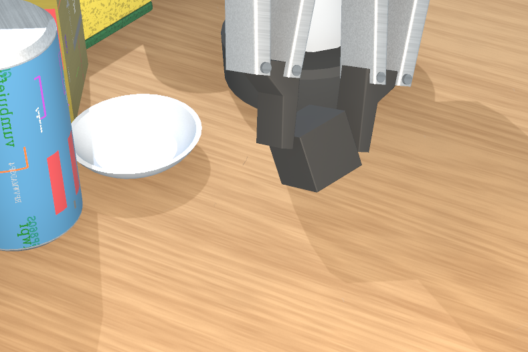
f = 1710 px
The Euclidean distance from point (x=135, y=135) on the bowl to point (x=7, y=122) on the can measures 13.6 centimetres.
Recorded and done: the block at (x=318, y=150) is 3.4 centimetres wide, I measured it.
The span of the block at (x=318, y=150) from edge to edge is 3.4 centimetres.
